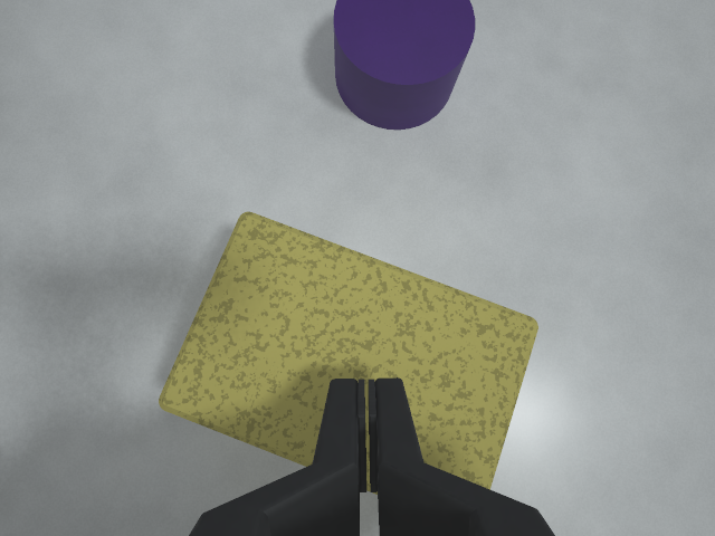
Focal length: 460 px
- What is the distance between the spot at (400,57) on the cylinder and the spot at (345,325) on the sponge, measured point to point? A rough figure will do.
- 0.1 m or so.
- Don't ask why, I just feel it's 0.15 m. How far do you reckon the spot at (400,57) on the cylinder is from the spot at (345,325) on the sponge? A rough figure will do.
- 0.1 m or so.
